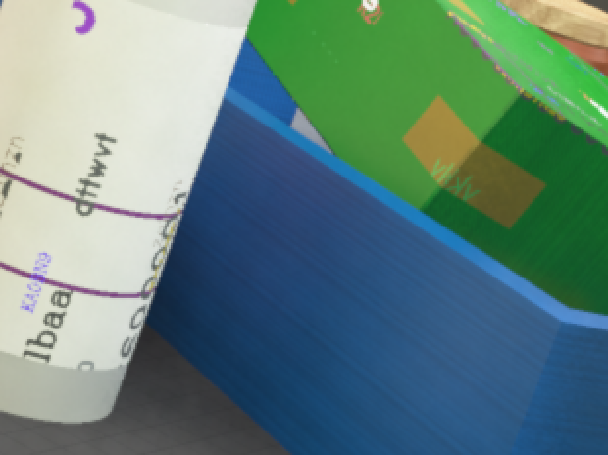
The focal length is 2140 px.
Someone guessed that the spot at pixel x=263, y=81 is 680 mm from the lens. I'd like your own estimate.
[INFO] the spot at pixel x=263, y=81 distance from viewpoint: 913 mm
